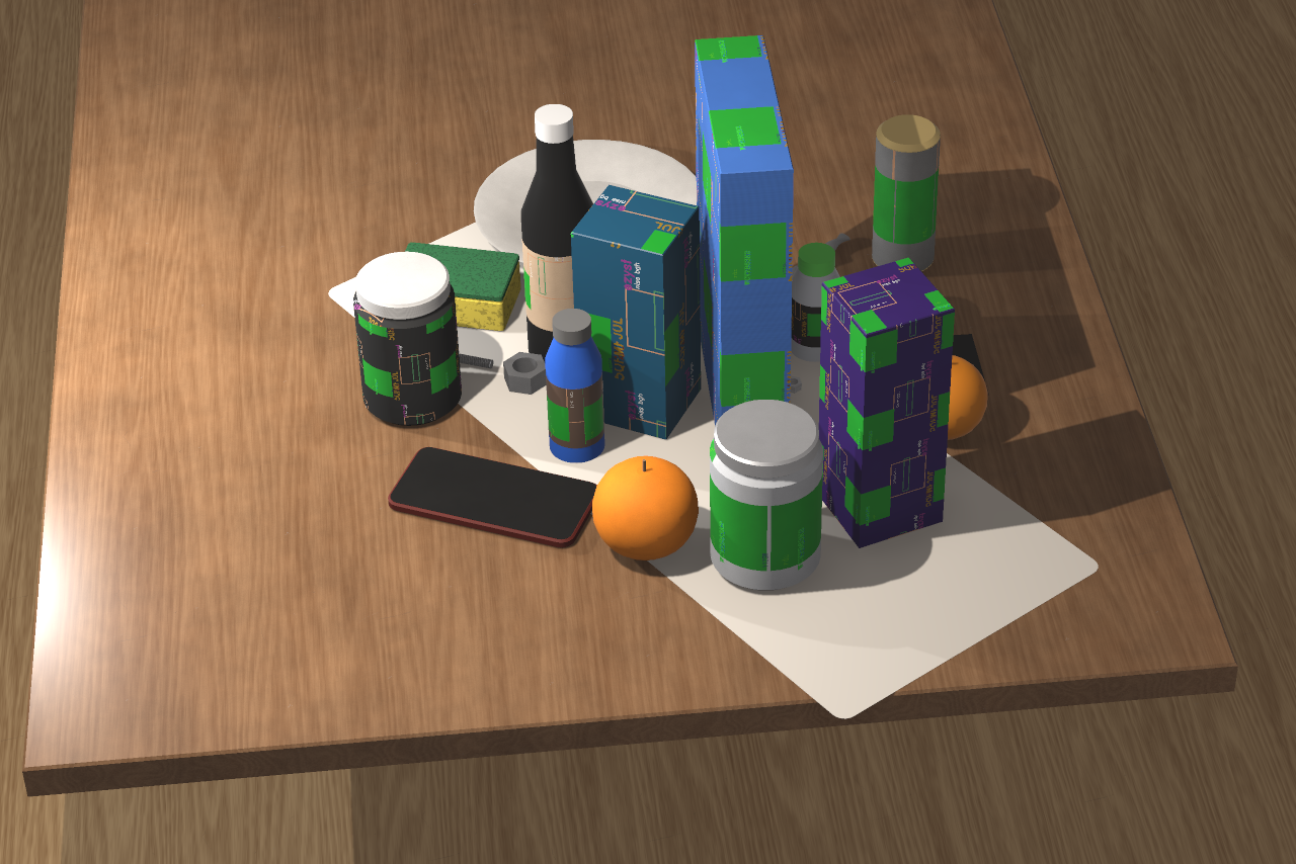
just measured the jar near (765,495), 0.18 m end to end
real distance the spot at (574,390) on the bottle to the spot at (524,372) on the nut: 0.15 m
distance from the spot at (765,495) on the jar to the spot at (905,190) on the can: 0.52 m
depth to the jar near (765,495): 2.76 m
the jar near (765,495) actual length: 0.18 m
